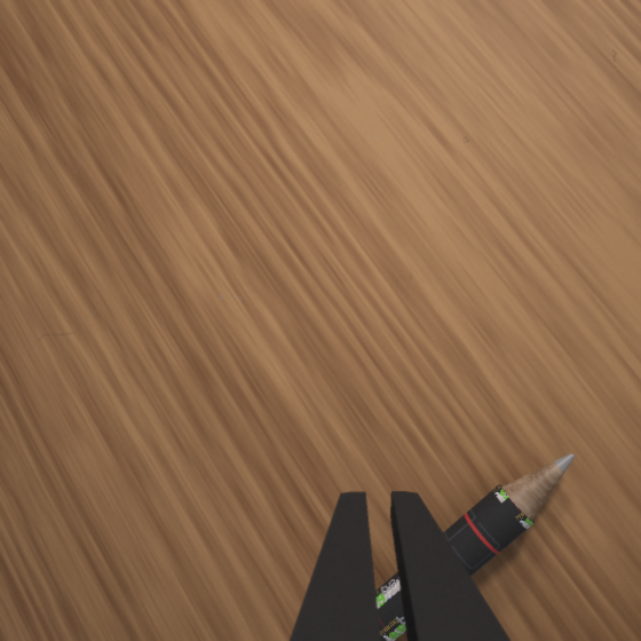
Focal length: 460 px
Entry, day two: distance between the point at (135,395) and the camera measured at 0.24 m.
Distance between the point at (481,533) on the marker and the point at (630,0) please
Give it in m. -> 0.234 m
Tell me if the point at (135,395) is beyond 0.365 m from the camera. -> No
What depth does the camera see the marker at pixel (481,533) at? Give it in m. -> 0.183 m
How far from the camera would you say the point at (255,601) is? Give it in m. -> 0.22 m
